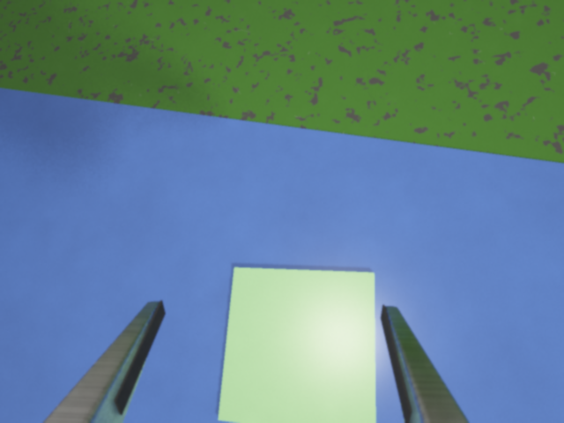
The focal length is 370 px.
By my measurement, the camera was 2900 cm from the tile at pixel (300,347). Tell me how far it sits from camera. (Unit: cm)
2900 cm can't be right. It looks like about 21.4 cm.

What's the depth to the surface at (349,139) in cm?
25.2 cm

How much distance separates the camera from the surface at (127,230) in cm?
26.2 cm

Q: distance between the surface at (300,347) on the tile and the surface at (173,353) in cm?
8 cm

